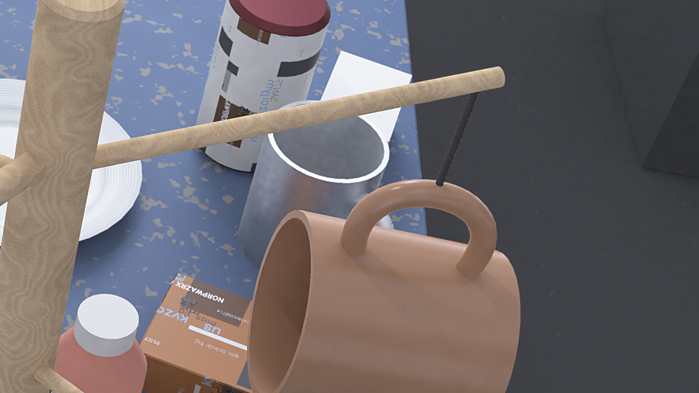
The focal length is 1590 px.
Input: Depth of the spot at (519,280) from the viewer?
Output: 226 cm
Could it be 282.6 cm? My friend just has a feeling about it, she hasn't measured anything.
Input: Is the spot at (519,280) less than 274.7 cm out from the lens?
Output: yes
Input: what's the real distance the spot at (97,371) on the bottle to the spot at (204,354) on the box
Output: 11.5 cm
